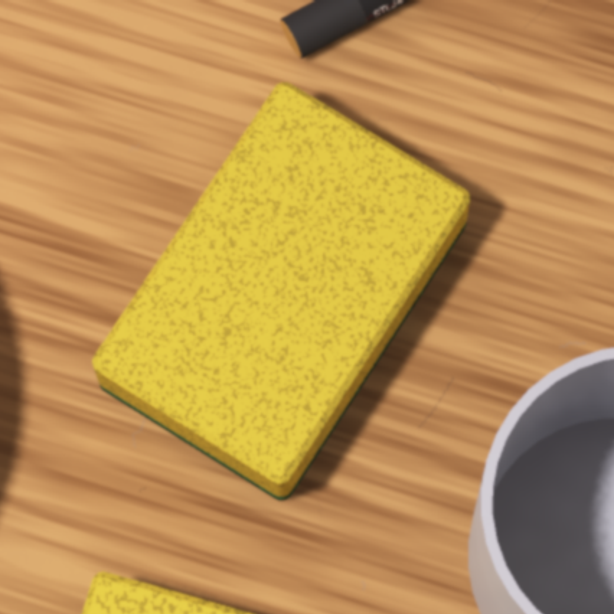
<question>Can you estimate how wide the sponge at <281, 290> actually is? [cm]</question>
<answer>7 centimeters</answer>
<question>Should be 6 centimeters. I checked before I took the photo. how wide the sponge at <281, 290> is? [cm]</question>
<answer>6 centimeters</answer>
